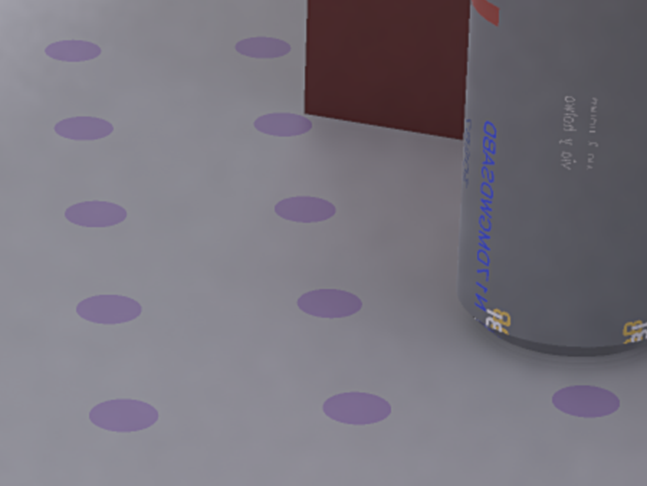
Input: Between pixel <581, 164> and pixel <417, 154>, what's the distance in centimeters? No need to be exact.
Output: 15
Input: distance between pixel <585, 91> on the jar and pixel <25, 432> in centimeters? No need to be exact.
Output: 16
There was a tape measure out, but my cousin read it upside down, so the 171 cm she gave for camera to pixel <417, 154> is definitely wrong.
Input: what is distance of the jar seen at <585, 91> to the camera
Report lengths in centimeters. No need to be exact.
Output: 90
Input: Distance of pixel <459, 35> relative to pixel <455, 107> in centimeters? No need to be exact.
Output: 2
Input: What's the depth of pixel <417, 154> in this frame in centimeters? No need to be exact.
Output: 105
